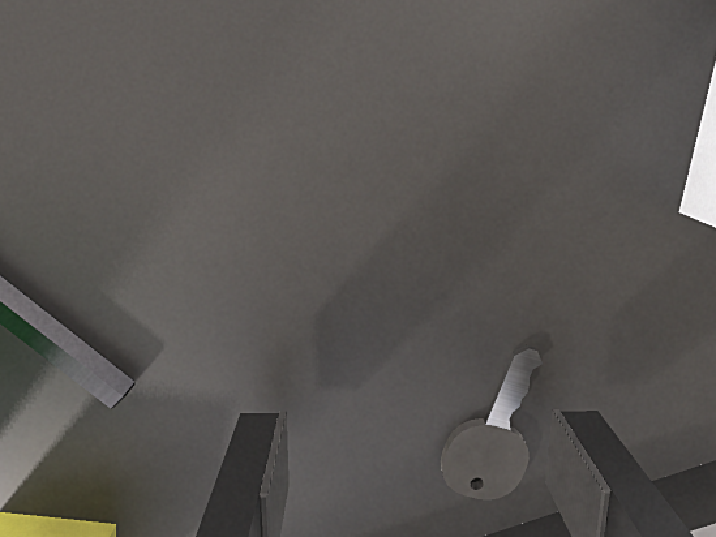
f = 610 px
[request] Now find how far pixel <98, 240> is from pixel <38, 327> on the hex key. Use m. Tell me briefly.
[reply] They're about 0.025 meters apart.
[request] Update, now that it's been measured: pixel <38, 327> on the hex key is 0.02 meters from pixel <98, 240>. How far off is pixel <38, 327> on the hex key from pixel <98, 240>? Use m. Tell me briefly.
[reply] It comes to 0.02 meters.
